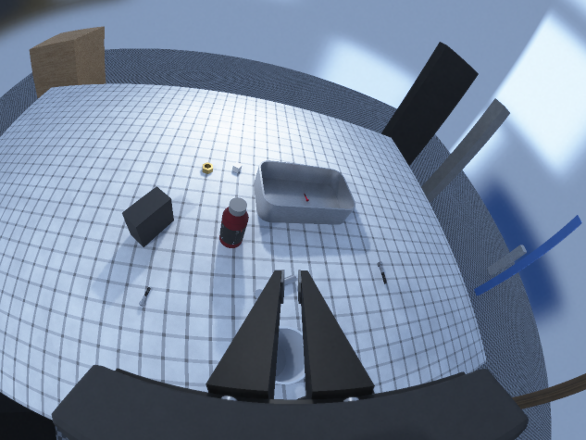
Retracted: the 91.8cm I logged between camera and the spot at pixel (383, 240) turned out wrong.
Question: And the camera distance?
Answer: 60.3cm

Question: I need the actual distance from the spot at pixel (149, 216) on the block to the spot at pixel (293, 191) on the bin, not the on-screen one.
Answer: 35cm

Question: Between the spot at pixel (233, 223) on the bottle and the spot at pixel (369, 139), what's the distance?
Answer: 80.2cm

